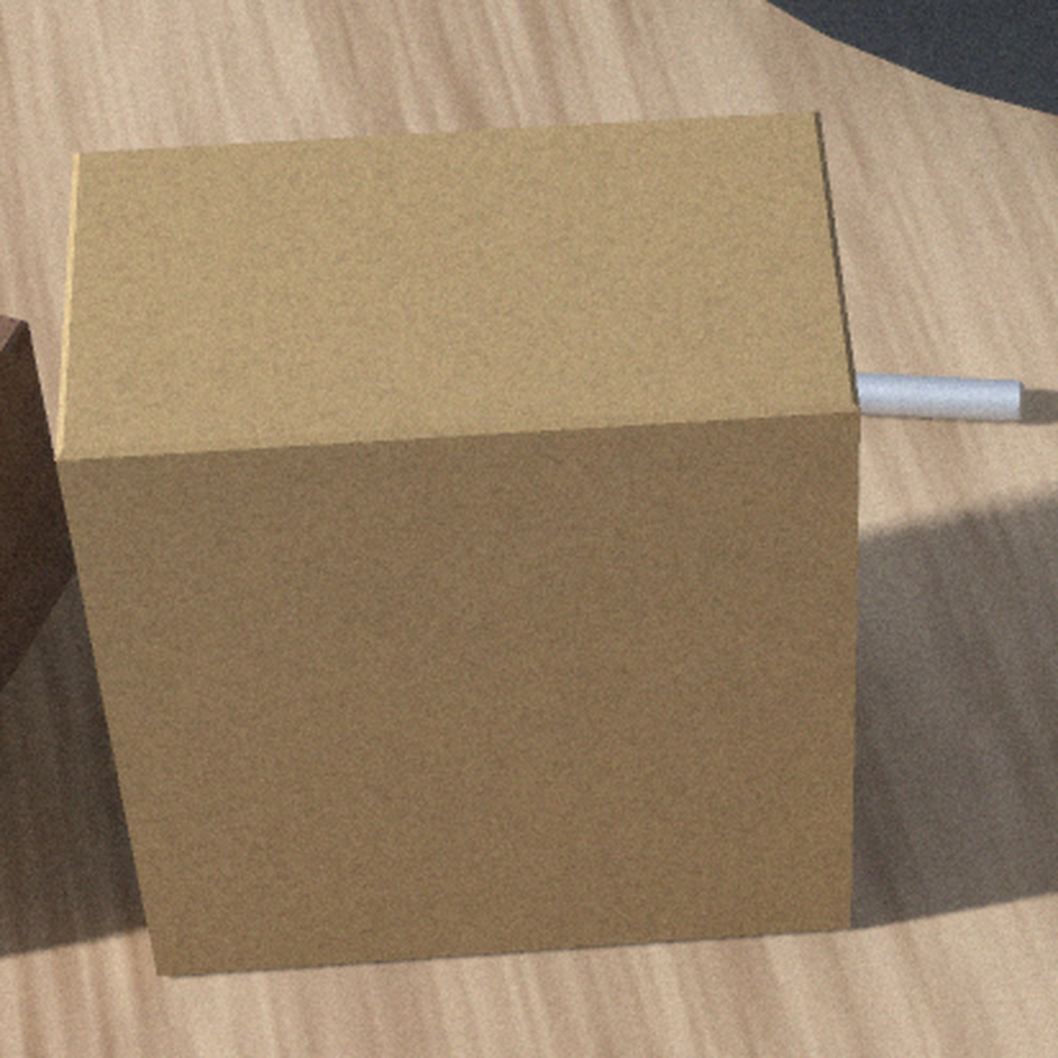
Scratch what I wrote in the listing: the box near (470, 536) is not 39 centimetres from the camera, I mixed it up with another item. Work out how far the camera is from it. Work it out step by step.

Real size ≈ 8.2 cm
Edge pixels: (78, 566), (855, 522)
Size in pixels = sqrt((855 - 78)^2 + (566 - 522)^2) = 778 px
Focal length ≈ 3940 px
Distance from the camera = focal length * real size / size in pixels = 3940 * 8.2 / 778 = 41.5 cm
